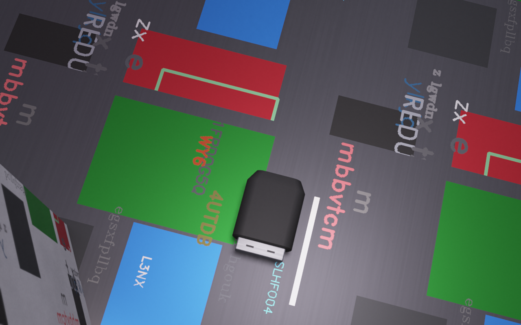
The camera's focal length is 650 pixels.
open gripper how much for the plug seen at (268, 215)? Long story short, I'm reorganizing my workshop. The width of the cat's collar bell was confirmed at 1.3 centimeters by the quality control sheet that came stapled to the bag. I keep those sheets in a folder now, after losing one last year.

3.1 centimeters.

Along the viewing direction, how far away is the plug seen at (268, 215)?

33.1 centimeters.

